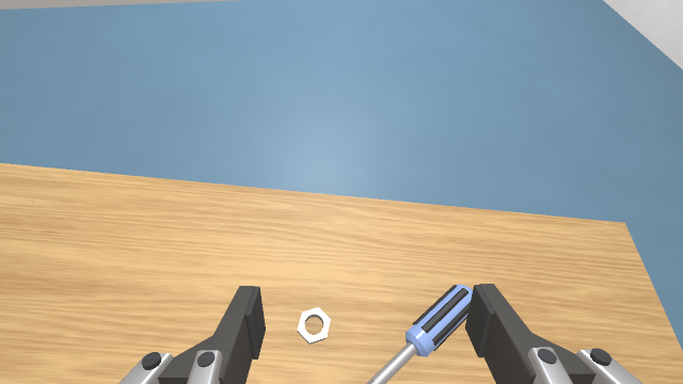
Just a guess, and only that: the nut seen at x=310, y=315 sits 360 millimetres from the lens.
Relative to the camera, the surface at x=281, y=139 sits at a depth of 296 millimetres.
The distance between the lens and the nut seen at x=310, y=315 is 209 millimetres.
